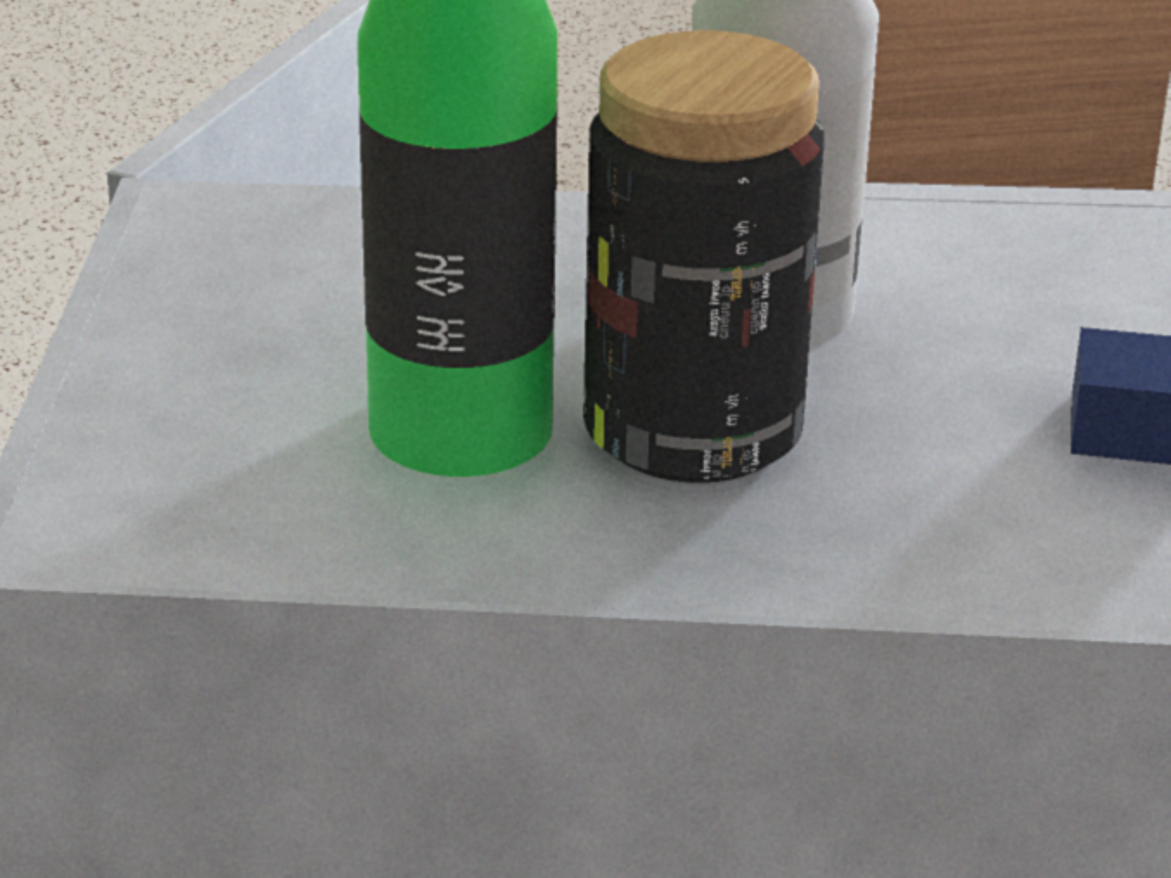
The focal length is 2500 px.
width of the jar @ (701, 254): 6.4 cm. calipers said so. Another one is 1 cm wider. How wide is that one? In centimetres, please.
7.4 cm

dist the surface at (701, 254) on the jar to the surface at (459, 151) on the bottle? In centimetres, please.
About 7.2 cm

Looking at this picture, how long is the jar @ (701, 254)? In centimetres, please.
About 12.9 cm

